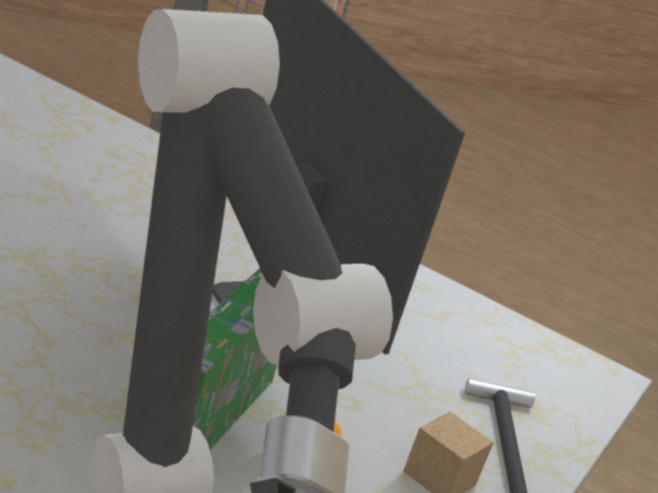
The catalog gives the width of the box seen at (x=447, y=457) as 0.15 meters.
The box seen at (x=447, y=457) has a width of 0.15 meters.
